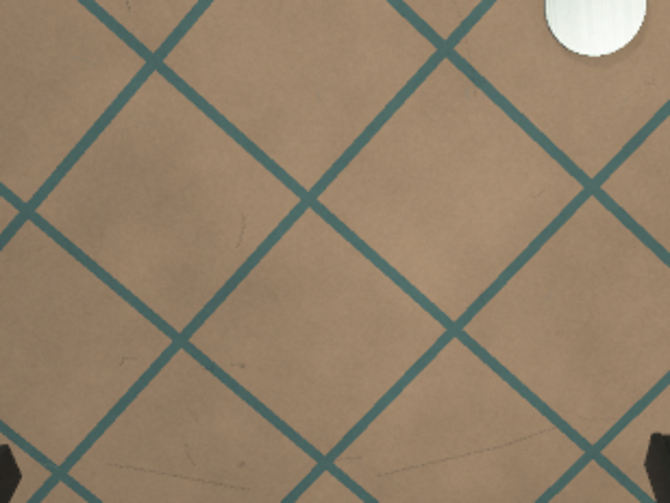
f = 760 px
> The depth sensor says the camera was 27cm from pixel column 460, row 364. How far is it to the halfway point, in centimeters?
13.5cm
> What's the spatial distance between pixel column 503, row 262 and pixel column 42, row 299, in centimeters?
16.2cm
